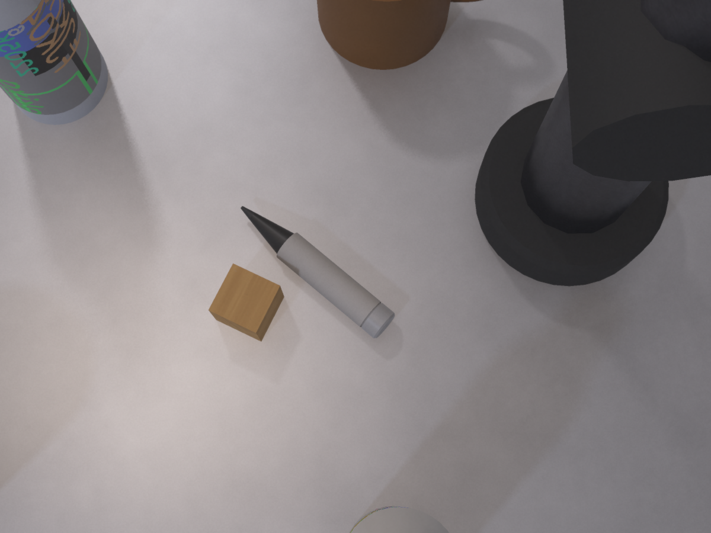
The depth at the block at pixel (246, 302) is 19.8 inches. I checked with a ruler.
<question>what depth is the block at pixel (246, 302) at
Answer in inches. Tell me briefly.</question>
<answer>The camera is 19.8 inches from the block at pixel (246, 302).</answer>
